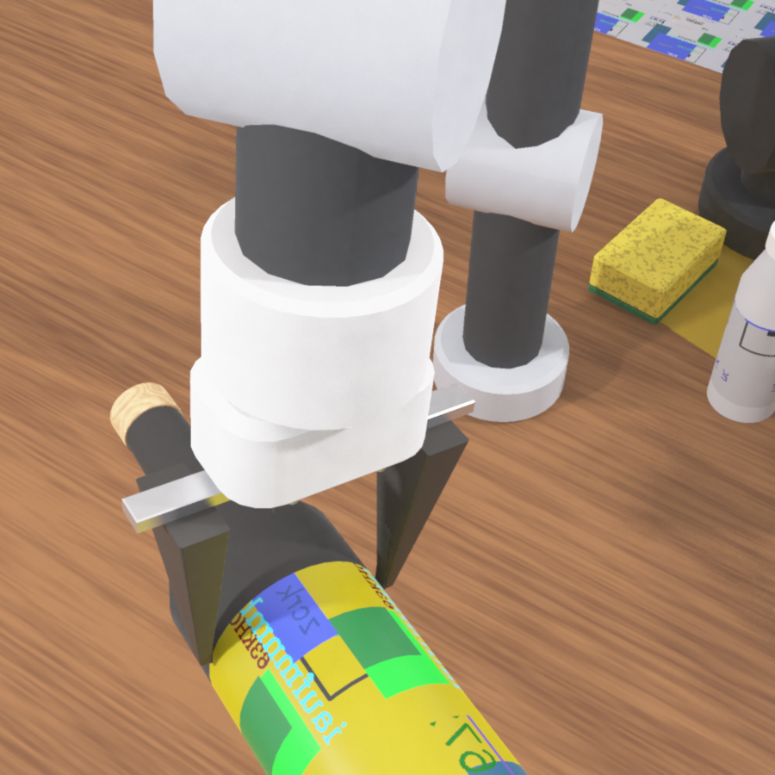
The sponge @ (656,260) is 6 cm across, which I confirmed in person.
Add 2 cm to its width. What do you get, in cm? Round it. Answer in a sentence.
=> That comes to 8 cm.
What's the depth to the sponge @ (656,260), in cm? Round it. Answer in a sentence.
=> It's 84 cm away.
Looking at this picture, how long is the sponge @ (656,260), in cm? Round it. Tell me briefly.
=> 9 cm end to end.
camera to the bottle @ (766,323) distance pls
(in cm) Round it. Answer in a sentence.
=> The camera is 72 cm from the bottle @ (766,323).
